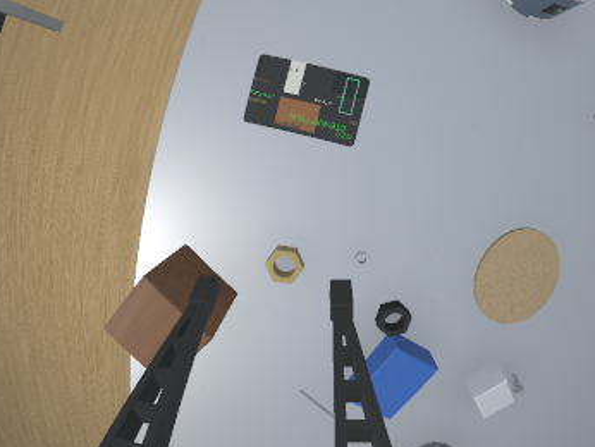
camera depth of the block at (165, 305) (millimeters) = 213
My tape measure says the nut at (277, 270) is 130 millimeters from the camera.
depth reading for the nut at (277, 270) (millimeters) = 130
